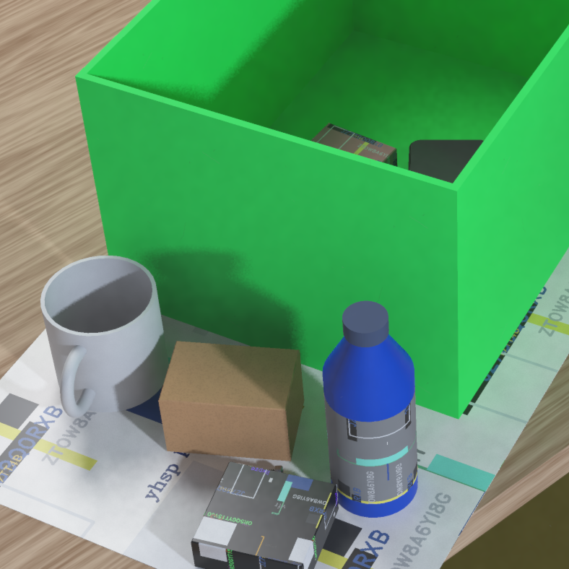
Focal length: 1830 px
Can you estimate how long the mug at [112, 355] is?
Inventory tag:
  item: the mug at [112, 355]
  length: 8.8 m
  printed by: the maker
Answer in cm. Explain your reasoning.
8.8 m can't be right, so I'll go by the picture.
Depth ≈ 136.5 cm
Opposite edges: (92, 257), (117, 411)
Span in pixels = √((117 - 92)² + (411 - 257)²) = 156 px
Actual span = depth · span in pixels / focal length = 136.5 · 156 / 1830 = 11.6 cm
